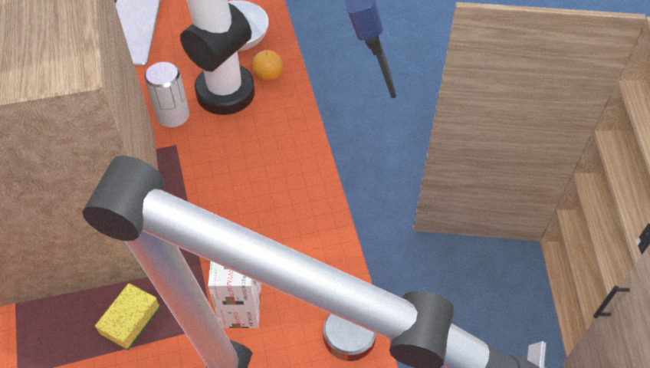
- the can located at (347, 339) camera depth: 1098 millimetres
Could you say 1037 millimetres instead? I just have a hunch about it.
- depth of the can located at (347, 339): 1098 millimetres
